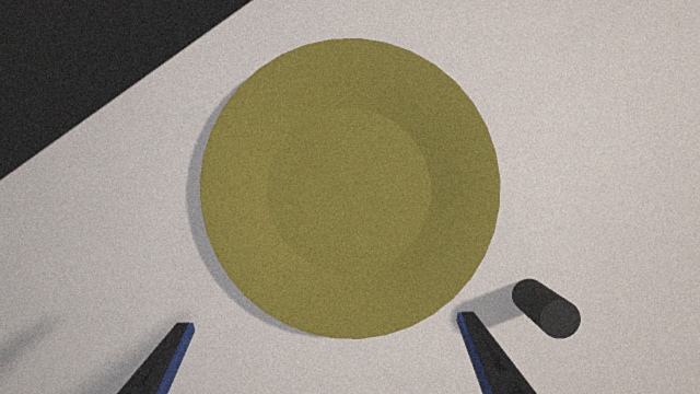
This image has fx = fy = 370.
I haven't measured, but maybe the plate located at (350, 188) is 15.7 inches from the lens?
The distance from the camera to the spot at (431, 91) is 11.6 inches.
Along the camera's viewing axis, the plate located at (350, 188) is 12.4 inches out.
